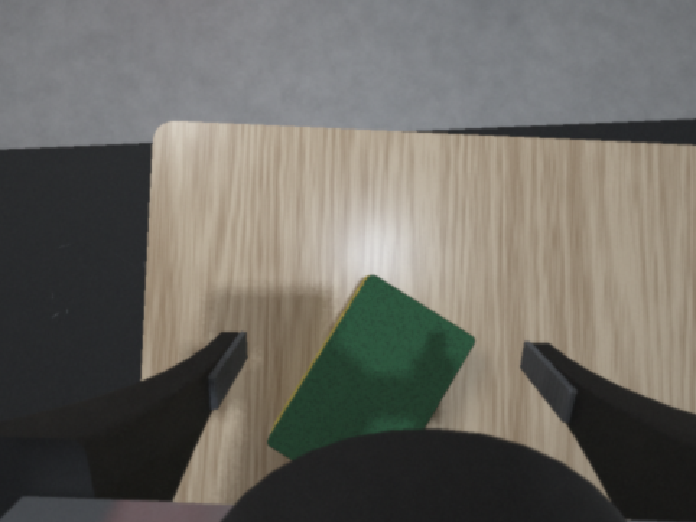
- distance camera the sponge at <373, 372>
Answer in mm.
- approximately 201 mm
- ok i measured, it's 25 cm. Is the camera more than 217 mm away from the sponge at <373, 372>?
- yep
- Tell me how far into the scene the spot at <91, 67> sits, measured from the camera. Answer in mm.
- approximately 1331 mm
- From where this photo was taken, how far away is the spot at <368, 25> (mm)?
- approximately 1383 mm
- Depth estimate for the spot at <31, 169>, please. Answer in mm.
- approximately 281 mm
